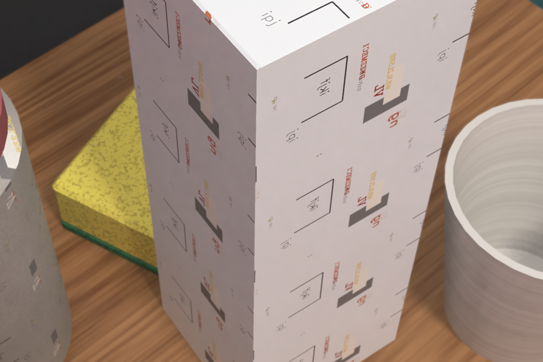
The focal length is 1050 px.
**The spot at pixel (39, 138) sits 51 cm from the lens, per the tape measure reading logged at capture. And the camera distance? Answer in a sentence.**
That's 51 cm.

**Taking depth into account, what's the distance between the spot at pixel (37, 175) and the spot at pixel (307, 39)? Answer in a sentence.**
I get 27.2 cm.

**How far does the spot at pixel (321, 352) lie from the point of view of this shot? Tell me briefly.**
40.6 cm.

